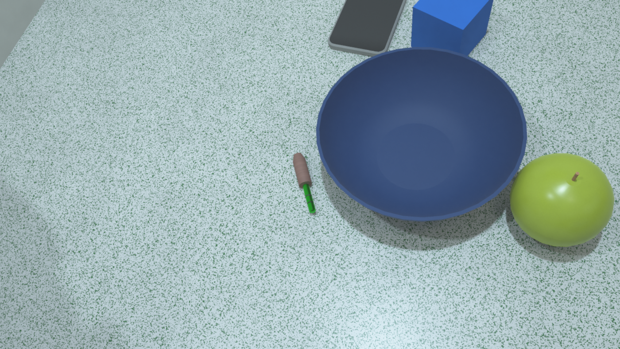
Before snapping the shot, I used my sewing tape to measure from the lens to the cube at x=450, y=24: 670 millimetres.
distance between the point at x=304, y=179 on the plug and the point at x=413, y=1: 359 millimetres.
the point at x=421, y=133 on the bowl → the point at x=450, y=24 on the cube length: 149 millimetres.
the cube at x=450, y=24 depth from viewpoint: 670 millimetres.
